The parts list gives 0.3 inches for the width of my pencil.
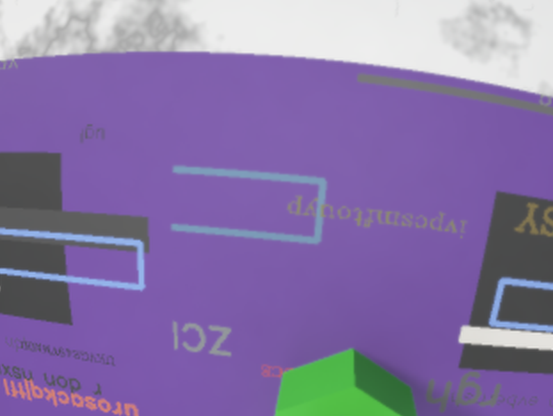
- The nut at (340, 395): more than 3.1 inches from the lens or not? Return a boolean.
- True
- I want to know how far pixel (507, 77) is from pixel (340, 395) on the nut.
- Roughly 3 inches.
